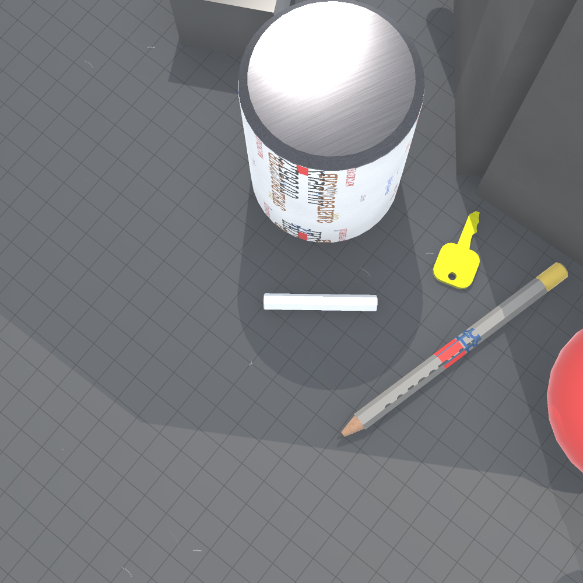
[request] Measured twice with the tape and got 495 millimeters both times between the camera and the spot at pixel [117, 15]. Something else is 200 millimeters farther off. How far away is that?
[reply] 695 millimeters
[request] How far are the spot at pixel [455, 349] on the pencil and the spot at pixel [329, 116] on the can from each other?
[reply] 138 millimeters
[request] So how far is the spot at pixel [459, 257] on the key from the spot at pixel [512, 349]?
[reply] 50 millimeters
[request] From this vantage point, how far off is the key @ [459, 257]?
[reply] 460 millimeters
